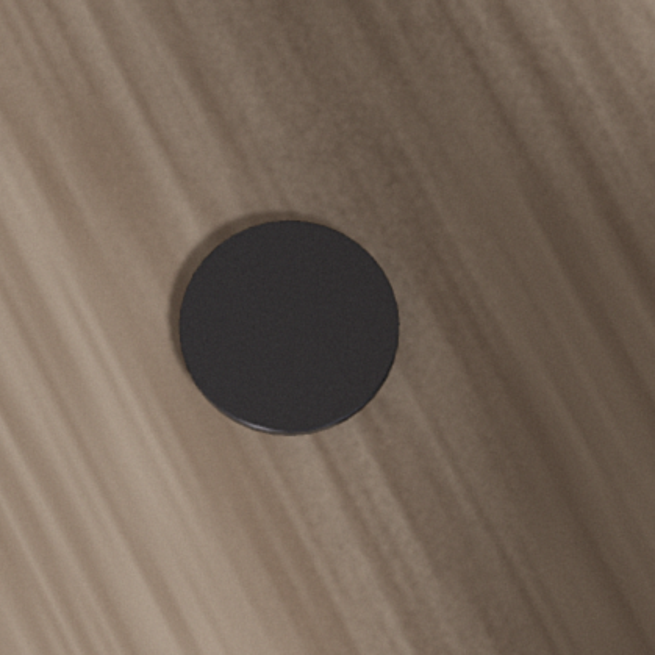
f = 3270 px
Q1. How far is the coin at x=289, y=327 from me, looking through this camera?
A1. 375mm

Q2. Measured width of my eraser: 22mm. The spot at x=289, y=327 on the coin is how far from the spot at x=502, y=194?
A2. 30mm

